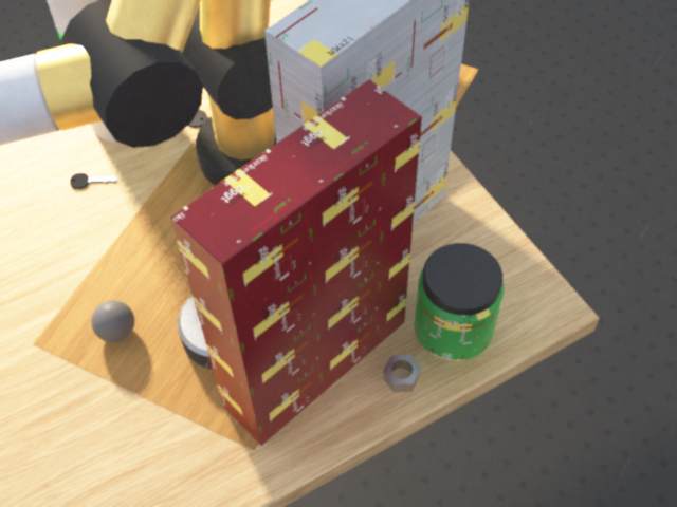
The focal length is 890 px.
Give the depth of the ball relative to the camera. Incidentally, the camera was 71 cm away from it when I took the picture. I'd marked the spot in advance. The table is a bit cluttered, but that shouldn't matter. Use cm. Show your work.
Depth = 71.0 cm, as given
Answer: 71.0 cm
